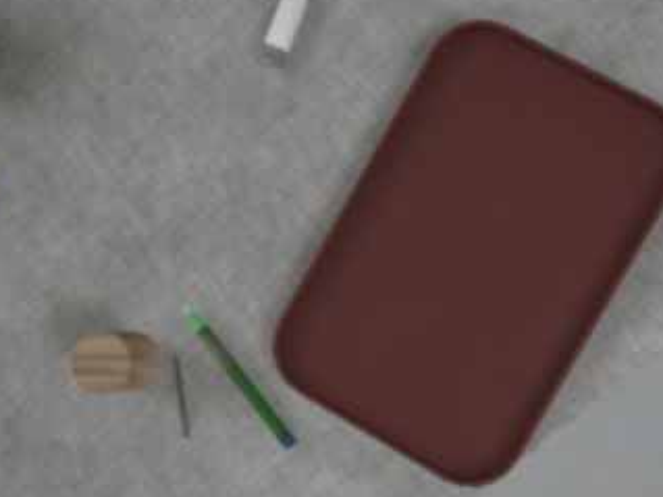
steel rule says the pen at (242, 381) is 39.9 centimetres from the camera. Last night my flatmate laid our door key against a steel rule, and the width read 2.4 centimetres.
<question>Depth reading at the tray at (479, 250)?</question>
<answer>The depth is 38.2 centimetres.</answer>
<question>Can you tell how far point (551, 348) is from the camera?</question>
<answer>The camera is 36.4 centimetres from point (551, 348).</answer>
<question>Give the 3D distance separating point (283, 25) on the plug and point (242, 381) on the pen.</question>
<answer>I get 22.2 centimetres.</answer>
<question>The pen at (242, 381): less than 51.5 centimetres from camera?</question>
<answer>yep</answer>
